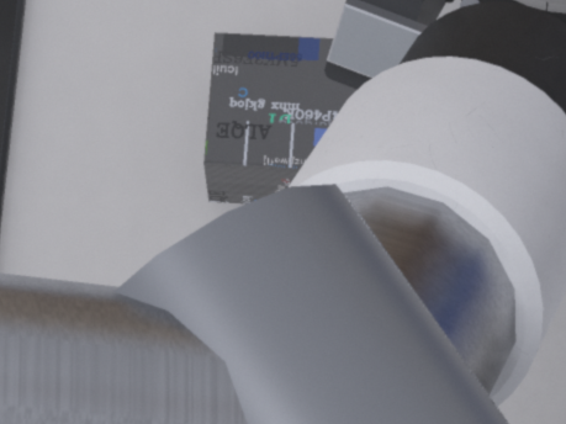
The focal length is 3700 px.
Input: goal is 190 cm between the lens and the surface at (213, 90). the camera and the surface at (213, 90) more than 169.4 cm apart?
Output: No.
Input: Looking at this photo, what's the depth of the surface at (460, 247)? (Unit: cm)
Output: 80.1 cm.
